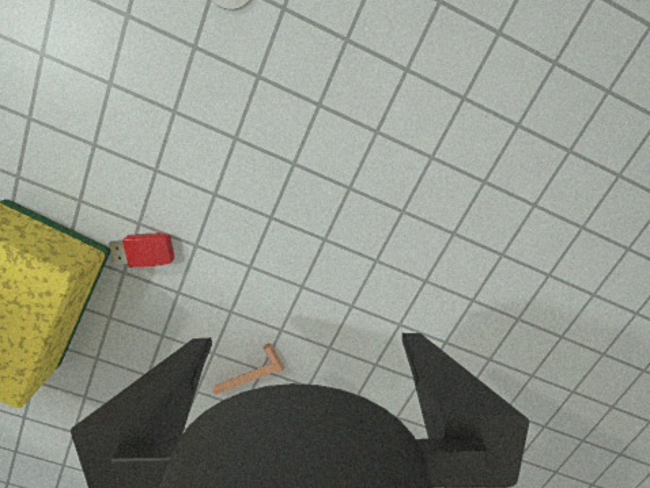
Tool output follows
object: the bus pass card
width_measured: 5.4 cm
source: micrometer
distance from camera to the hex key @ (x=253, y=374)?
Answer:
about 26.4 cm
